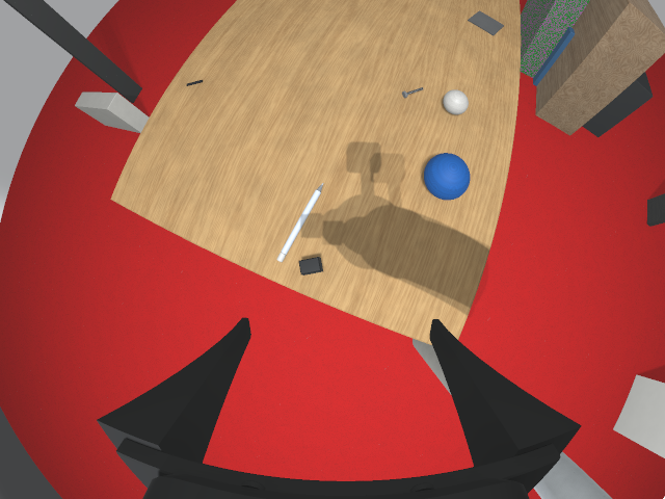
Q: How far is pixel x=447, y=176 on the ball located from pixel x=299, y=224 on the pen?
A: 21.4cm
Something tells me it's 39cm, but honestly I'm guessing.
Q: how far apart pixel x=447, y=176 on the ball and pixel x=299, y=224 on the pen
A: 21.4cm
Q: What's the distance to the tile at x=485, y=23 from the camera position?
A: 41.9cm
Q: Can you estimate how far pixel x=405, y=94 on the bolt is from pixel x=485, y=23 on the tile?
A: 33.6cm
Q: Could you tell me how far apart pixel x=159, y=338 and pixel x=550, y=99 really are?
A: 249.8cm
